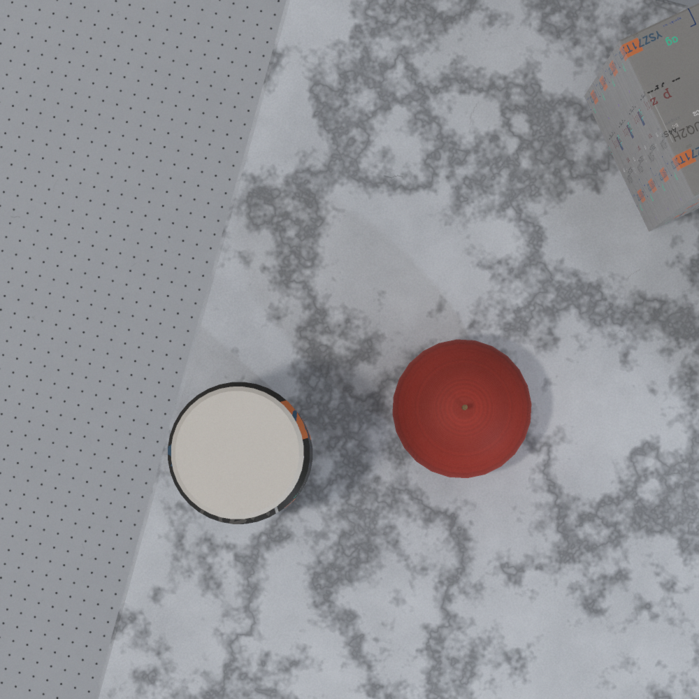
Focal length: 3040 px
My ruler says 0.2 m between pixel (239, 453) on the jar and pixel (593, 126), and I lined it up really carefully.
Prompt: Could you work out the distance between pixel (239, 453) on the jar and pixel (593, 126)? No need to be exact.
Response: 0.2 m, as you mentioned.

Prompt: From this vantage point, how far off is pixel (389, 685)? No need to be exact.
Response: That's 1.1 m.

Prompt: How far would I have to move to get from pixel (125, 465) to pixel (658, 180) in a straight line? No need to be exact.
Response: I get 0.6 m.

